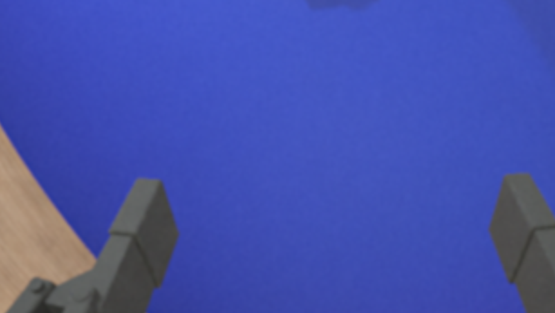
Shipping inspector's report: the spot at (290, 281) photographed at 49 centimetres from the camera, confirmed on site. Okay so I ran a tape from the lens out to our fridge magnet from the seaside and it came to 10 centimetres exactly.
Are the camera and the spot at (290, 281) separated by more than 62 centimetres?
no
